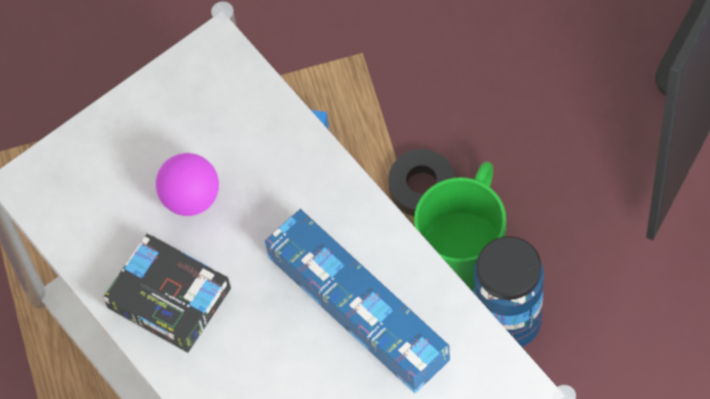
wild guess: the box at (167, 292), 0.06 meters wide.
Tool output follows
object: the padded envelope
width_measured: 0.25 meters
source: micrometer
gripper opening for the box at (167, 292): 0.09 meters
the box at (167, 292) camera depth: 2.13 meters
